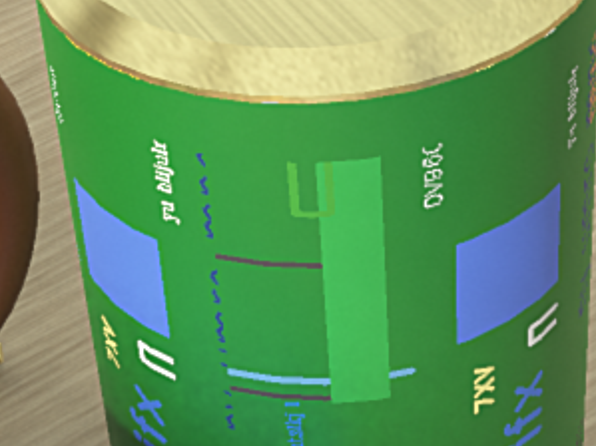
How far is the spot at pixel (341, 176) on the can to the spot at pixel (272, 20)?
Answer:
roughly 20 millimeters
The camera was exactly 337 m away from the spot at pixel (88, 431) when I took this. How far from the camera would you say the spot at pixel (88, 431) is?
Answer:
It looks closer to 337 millimeters, so I'd double-check that 337 m.
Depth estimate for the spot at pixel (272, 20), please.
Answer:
roughly 231 millimeters
